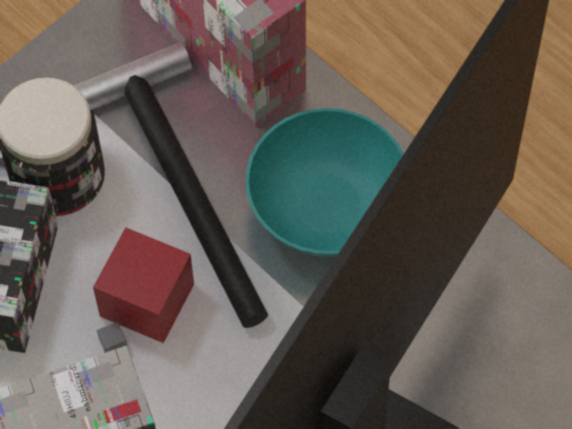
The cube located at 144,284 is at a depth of 1.66 m.
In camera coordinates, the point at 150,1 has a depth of 1.83 m.
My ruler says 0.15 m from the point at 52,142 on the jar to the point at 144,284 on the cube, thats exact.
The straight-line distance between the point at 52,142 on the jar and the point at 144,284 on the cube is 0.15 m.
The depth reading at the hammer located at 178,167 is 1.83 m.
